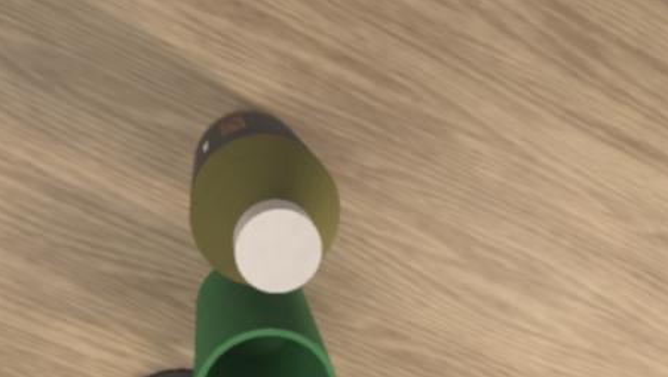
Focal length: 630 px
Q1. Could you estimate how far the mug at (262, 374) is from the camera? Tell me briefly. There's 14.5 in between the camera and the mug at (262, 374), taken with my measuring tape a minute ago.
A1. Relative to the camera, the mug at (262, 374) sits at a depth of 14.5 in.

